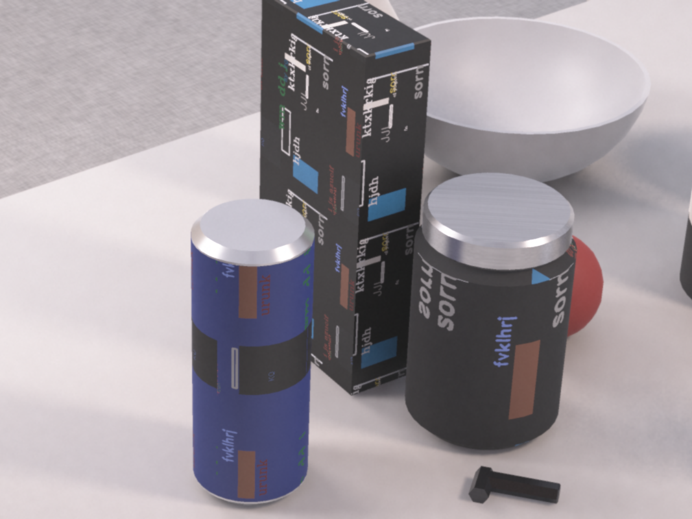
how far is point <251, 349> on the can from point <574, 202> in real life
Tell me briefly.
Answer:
That's roughly 359 millimetres.
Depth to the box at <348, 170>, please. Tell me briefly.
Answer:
Close to 854 millimetres.
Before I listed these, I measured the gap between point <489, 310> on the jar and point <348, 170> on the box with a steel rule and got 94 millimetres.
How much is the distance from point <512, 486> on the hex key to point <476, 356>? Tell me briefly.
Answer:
62 millimetres
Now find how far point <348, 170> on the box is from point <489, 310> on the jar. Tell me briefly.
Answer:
From what you told me, 94 millimetres.
